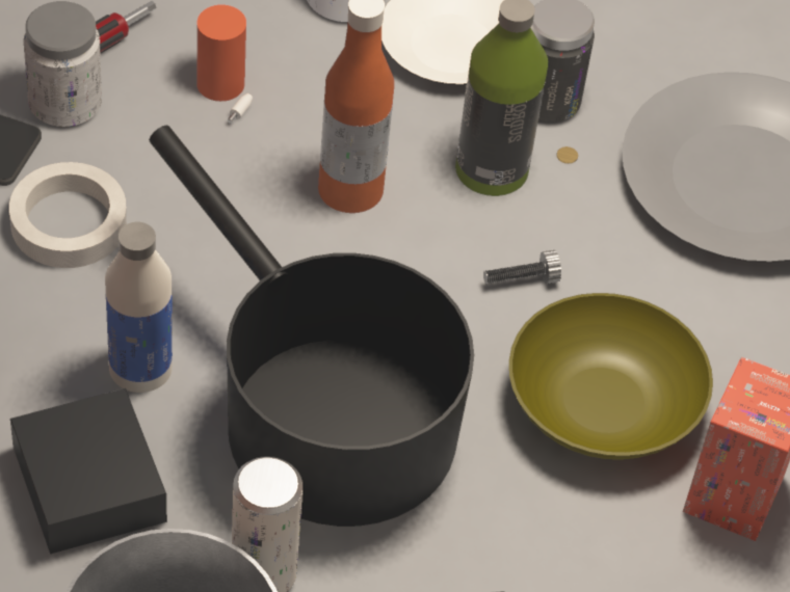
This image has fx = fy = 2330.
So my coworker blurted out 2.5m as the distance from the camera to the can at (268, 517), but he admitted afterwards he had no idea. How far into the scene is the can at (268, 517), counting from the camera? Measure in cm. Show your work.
Physical size ~ 5.1 cm
Opposite edges: (232, 525), (298, 527)
Size in the image = sqrt((298 - 232)**2 + (527 - 525)**2) = 66 px
Distance = focal length * physical size / size in the image = 2330 * 5.1 / 66 = 180.0 cm
